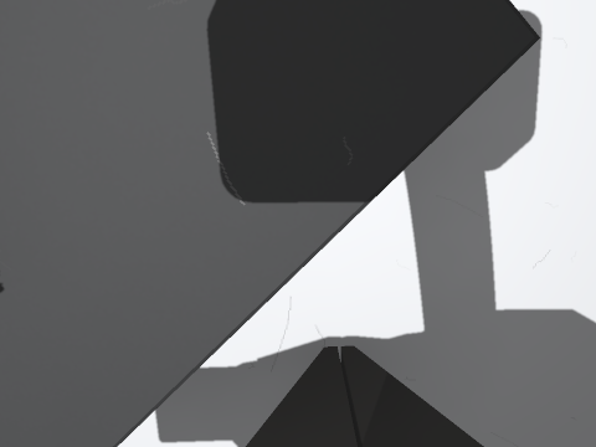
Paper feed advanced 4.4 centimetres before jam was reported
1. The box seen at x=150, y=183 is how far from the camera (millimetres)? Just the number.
63
